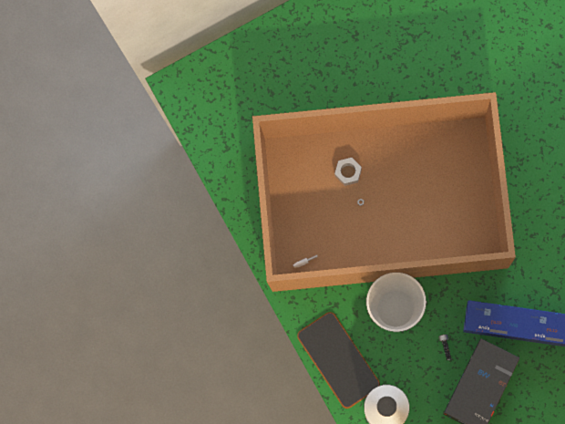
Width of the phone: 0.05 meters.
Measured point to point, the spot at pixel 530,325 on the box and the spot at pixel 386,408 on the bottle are 0.21 meters apart.
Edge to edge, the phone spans 0.05 meters.
